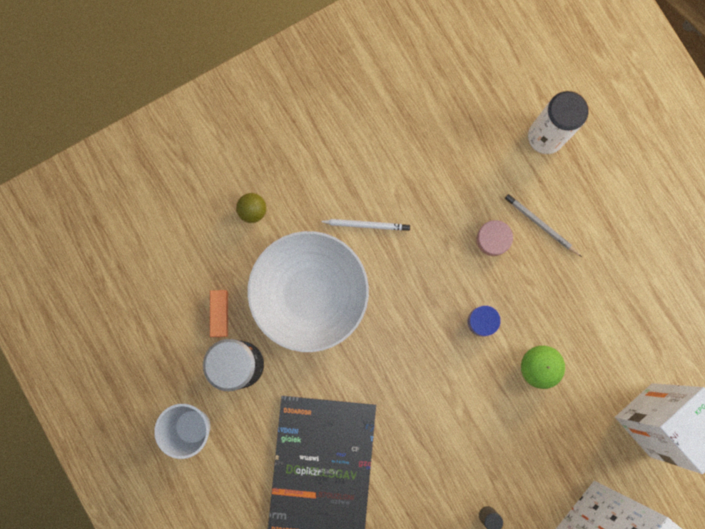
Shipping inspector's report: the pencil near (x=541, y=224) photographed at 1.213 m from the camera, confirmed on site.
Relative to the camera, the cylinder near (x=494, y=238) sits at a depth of 1.198 m.
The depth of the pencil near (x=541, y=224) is 1.213 m.
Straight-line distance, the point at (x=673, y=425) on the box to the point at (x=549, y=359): 0.189 m.
